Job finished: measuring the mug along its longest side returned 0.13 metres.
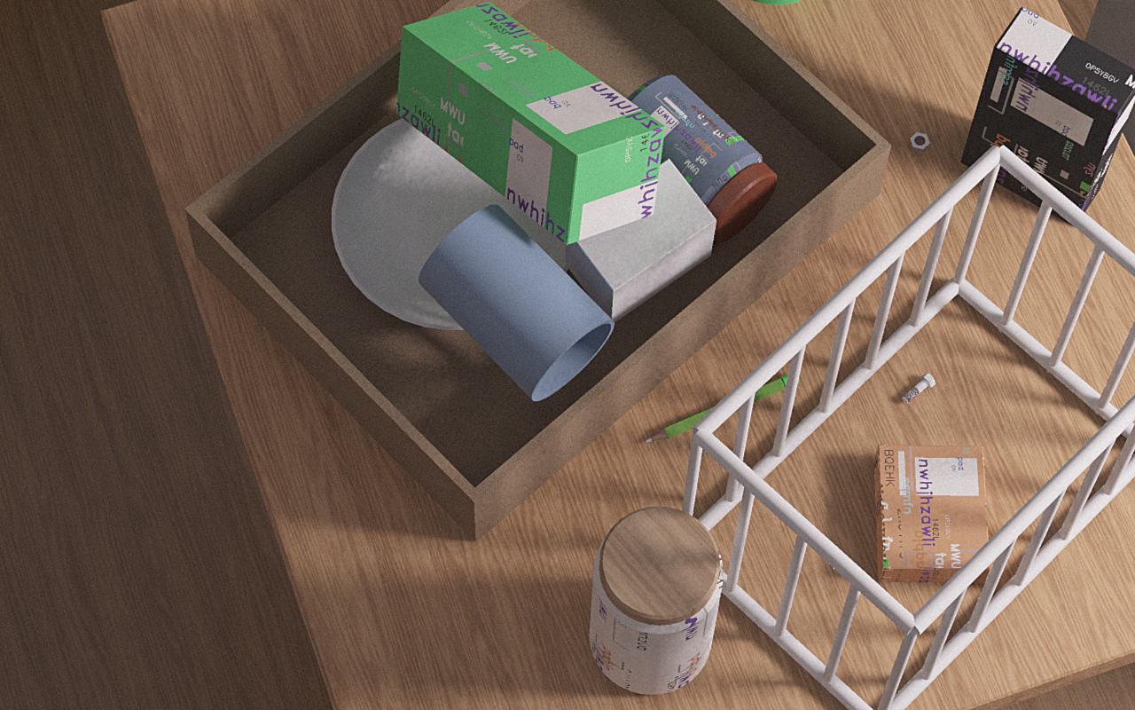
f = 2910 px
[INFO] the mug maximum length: 0.13 metres
